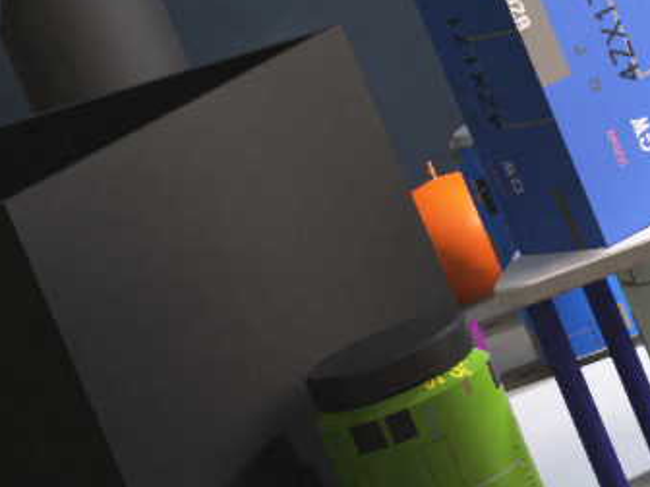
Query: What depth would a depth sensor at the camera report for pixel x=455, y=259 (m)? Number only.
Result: 2.29
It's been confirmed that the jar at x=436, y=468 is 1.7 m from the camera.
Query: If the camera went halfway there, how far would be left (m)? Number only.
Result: 0.85
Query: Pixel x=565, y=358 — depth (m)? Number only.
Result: 1.56
